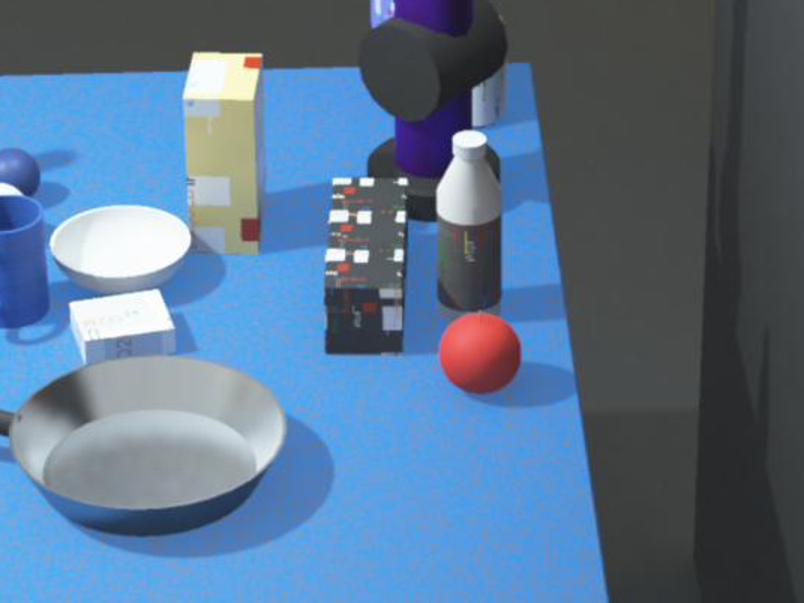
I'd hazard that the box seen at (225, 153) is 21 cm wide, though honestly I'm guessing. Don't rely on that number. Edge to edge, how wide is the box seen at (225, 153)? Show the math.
Depth ≈ 329.0 cm
Endpoints: (186, 155), (264, 152)
Apparent size = sqrt((264 - 186)^2 + (155 - 152)^2) = 78 px
Focal length ≈ 3470 px
Physical size = depth * apparent size / focal length = 329.0 * 78 / 3470 = 7.4 cm
